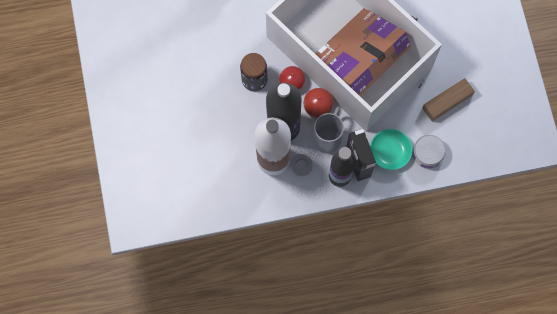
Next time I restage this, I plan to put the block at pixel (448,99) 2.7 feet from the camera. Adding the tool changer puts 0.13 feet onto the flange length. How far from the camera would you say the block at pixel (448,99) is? Roughly 9.1 feet.
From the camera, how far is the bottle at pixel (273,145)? Around 8.2 feet.
